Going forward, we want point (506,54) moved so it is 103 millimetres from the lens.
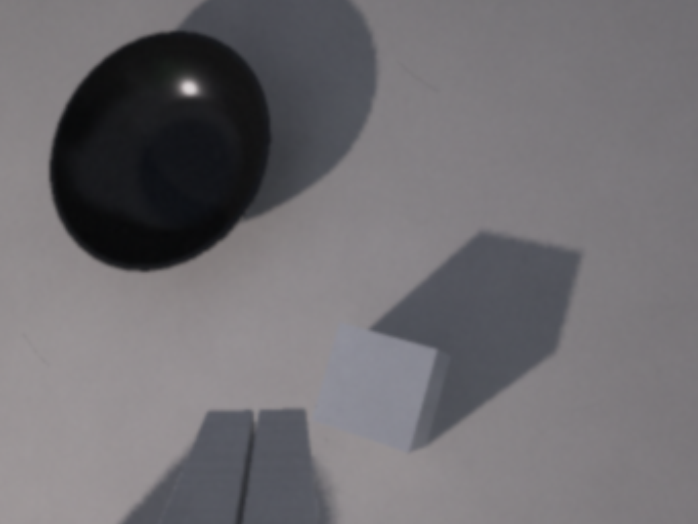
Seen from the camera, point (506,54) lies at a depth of 321 millimetres.
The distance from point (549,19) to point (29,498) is 343 millimetres.
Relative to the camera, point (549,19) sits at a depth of 319 millimetres.
